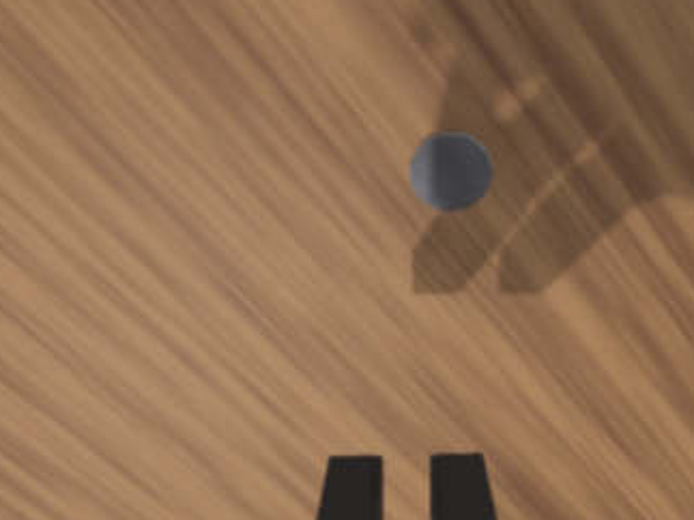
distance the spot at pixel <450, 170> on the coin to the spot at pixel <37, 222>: 102 mm.
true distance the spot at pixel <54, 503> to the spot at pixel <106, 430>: 33 mm.
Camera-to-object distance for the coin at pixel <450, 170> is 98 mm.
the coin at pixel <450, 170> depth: 98 mm.
